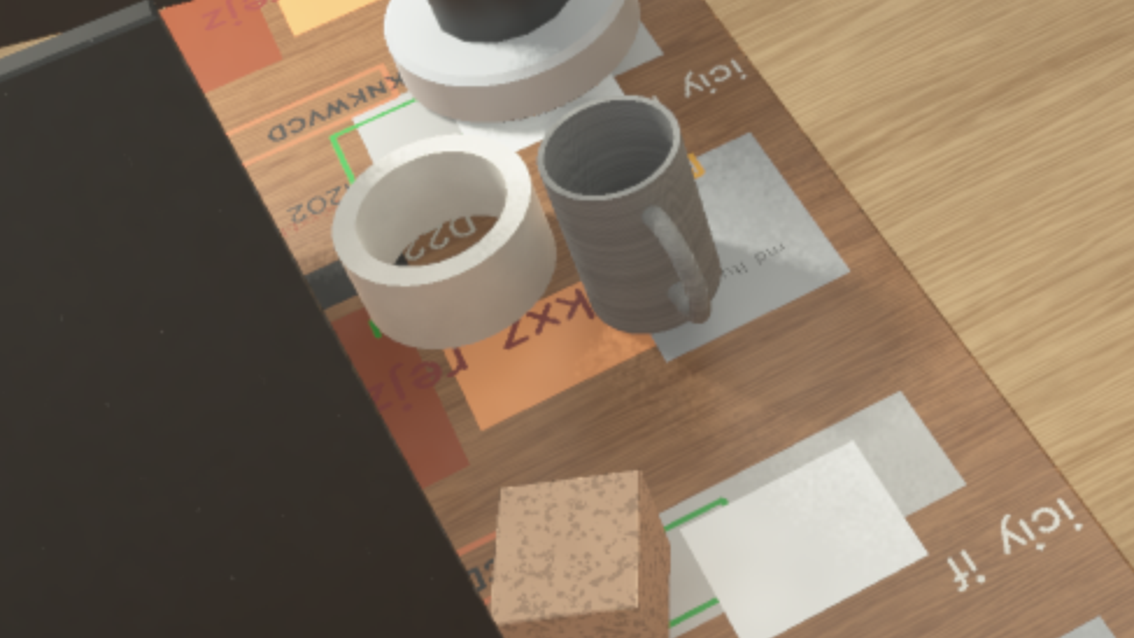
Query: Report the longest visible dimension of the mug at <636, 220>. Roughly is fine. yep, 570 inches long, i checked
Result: About 4 inches, going by the photo. Is 570 inches a typo?
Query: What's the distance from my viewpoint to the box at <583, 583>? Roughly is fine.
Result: 29 inches
